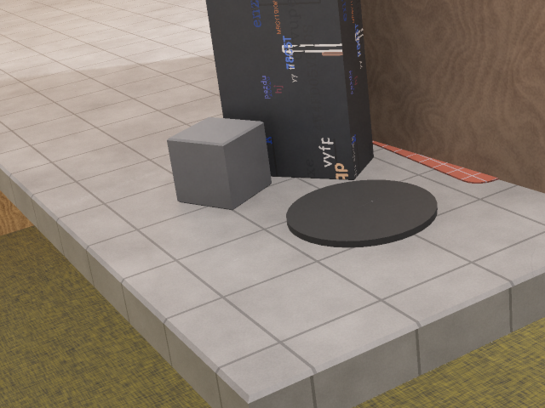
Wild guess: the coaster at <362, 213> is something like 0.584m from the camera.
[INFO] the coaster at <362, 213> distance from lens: 0.528m.
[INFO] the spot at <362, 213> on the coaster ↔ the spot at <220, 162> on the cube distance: 0.093m.
